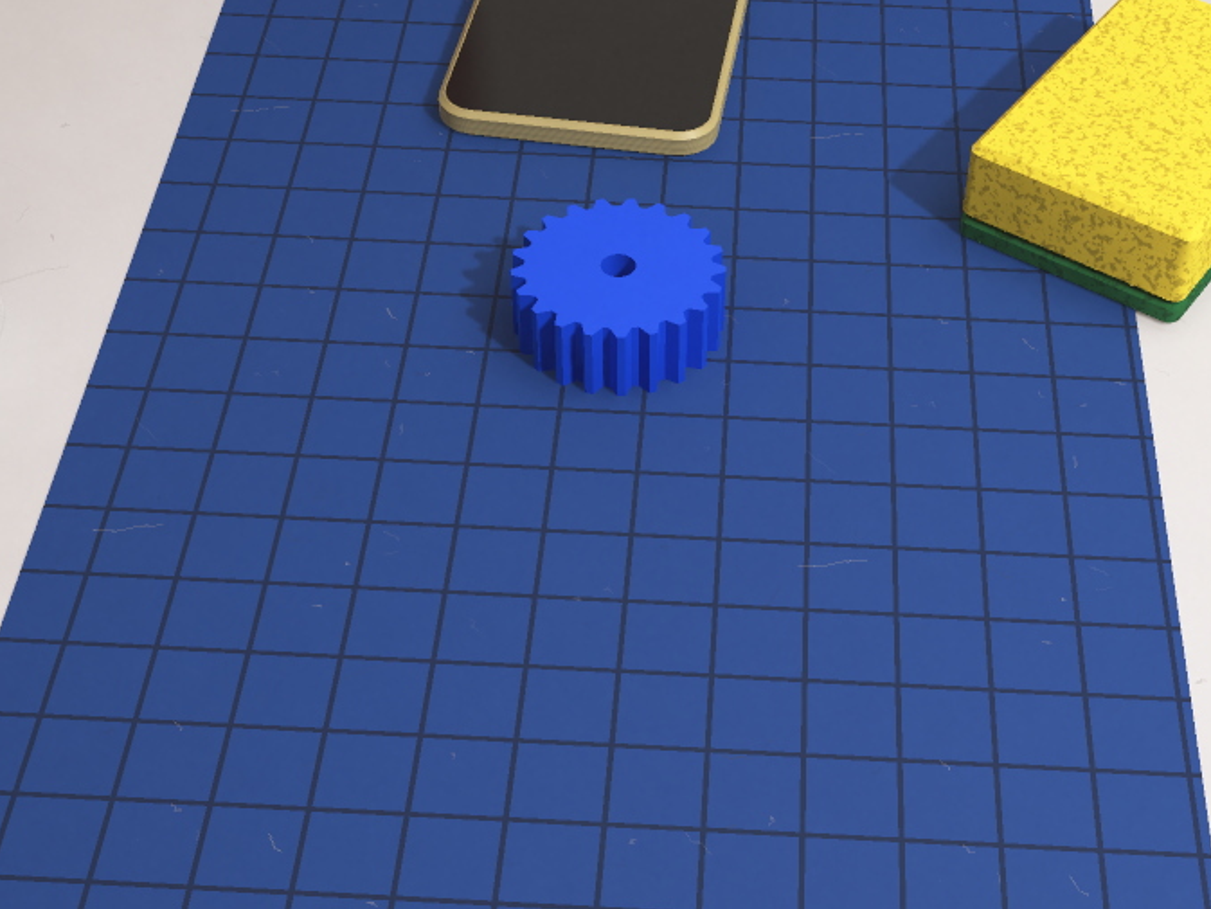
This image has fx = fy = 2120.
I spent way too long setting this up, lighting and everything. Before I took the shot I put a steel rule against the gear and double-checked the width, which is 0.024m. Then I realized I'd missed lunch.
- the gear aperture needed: 0.024m
